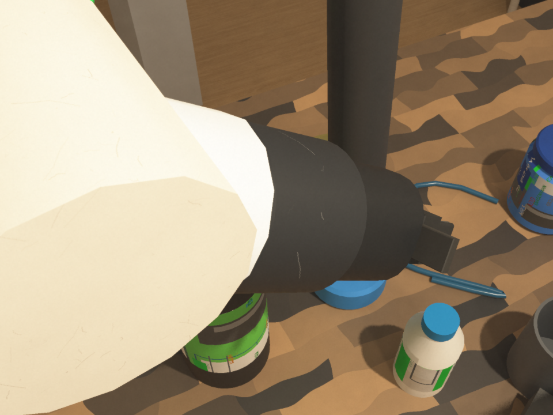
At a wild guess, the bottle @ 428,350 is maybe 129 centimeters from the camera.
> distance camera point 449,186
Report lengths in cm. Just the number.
75
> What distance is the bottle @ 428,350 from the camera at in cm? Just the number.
53
